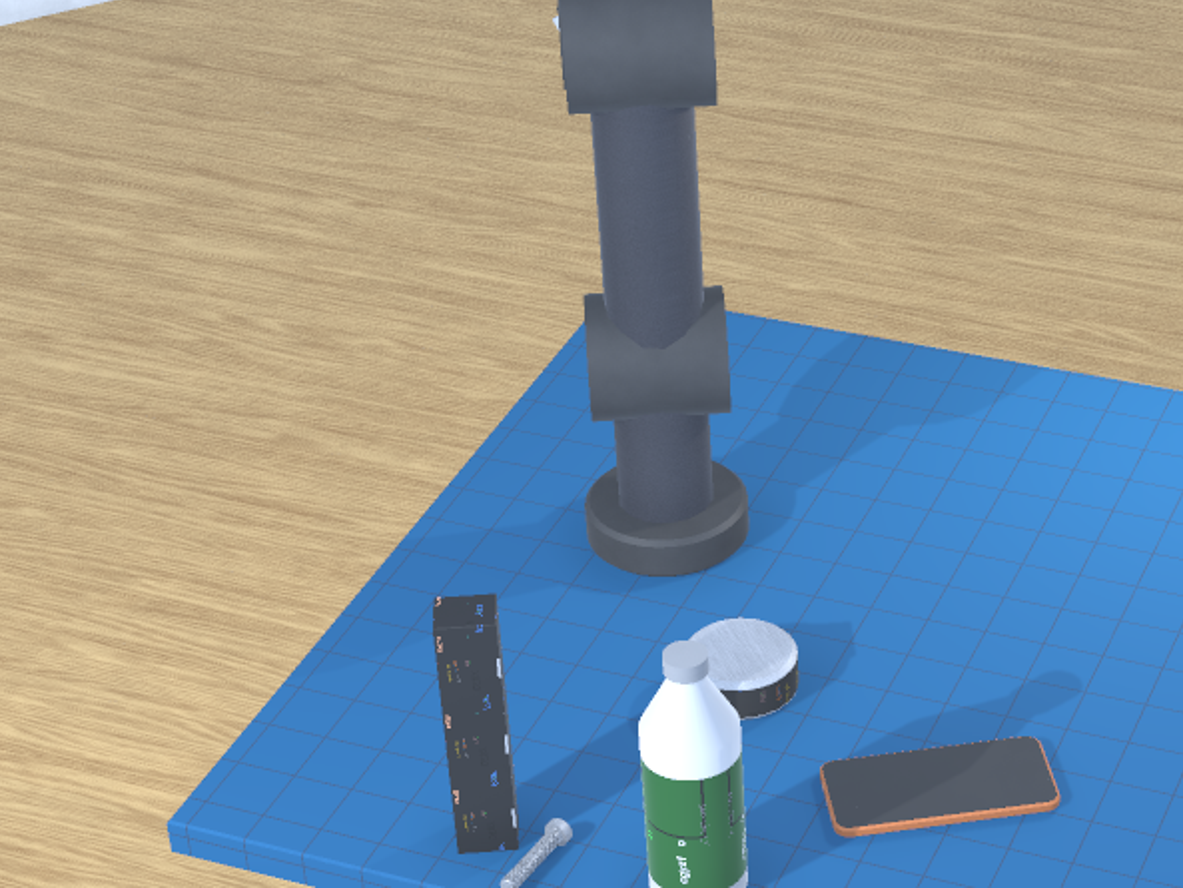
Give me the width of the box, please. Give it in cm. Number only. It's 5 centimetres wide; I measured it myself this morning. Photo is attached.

5

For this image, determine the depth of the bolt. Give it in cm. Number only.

252

